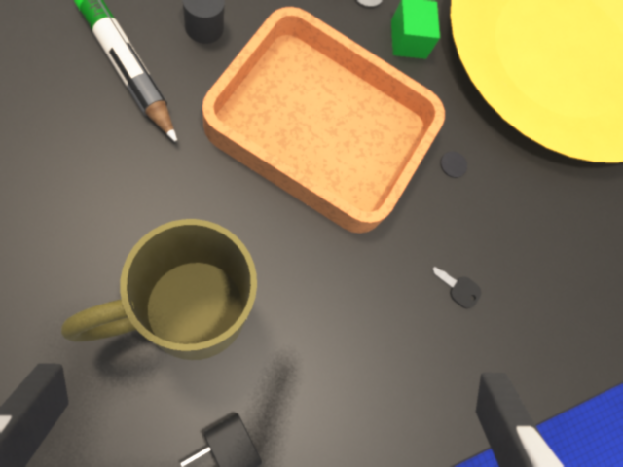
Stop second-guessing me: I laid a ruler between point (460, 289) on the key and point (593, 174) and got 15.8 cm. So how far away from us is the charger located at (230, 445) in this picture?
Roughly 30.6 cm
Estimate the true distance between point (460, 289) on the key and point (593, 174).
15.8 cm
